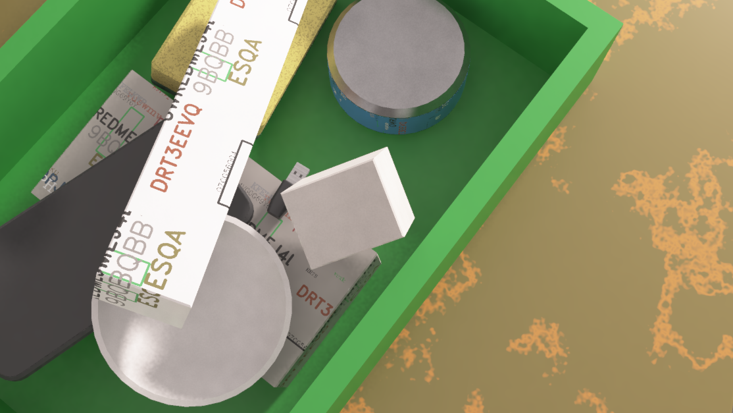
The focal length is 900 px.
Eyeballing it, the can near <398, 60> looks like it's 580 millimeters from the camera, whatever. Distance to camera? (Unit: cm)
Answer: 52.7
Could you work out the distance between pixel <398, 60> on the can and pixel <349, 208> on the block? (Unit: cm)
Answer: 13.3
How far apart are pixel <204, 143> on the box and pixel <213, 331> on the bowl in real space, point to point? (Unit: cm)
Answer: 10.5
